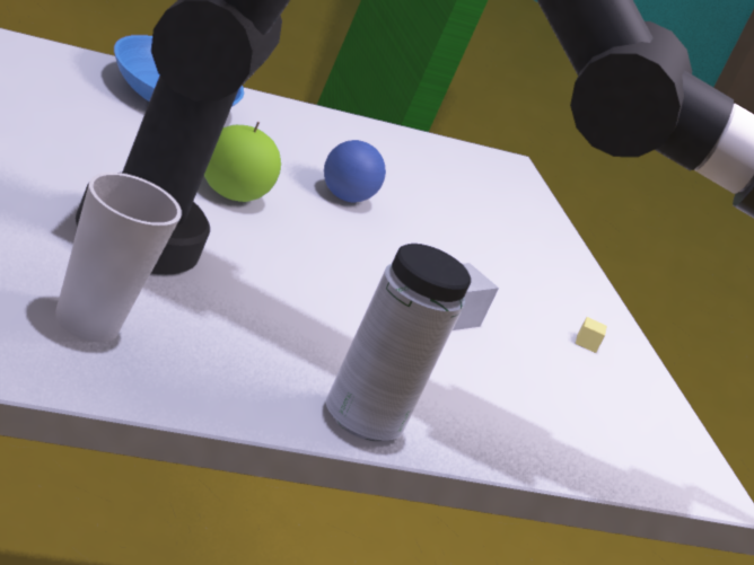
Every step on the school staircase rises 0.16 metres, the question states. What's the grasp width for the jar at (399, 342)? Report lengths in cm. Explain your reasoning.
Distance from the camera ≈ 172.2 cm
Edges: (361, 325), (437, 361)
Span in pixels = √((437 − 361)² + (361 − 325)²) = 84 px
Focal length ≈ 2300 px
Real span = distance from the camera × span in pixels ÷ focal length = 172.2 × 84 ÷ 2300 = 6.3 cm
